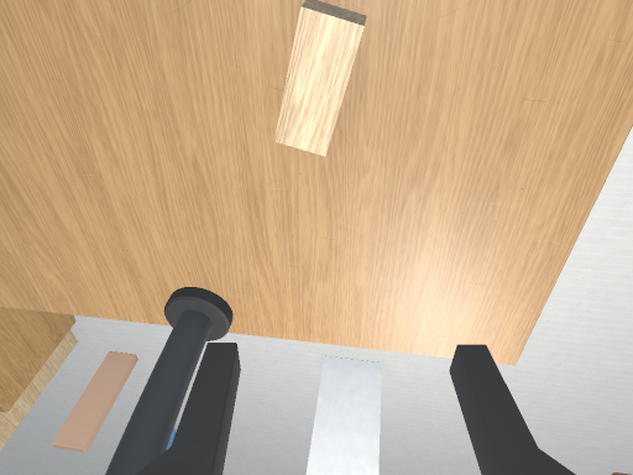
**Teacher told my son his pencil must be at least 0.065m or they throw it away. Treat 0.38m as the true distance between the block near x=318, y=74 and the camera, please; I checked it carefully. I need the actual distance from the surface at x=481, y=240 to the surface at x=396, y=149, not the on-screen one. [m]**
0.163m.

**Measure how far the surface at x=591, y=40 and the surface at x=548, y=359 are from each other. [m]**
2.337m.

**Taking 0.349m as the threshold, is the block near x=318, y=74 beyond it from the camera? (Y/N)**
Y.

